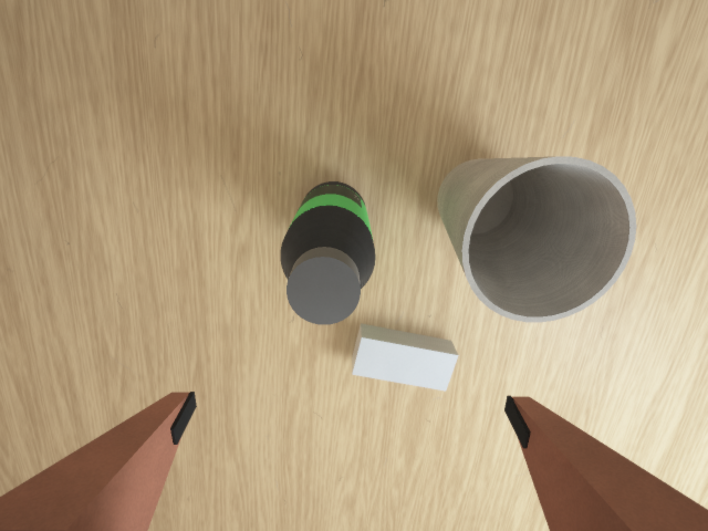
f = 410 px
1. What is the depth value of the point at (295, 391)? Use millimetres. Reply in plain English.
Around 347 mm.
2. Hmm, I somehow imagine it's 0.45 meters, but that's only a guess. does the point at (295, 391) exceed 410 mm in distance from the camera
No
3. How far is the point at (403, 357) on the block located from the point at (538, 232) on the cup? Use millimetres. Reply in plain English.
Approximately 132 mm.
